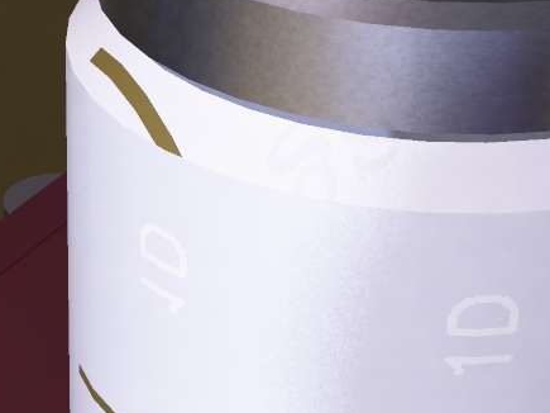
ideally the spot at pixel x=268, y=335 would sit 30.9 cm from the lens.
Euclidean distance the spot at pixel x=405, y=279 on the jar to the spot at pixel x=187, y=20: 3.4 cm
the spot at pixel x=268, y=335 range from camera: 21.6 cm
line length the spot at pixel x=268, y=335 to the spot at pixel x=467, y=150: 2.9 cm
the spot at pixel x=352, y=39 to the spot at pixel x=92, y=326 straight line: 5.5 cm
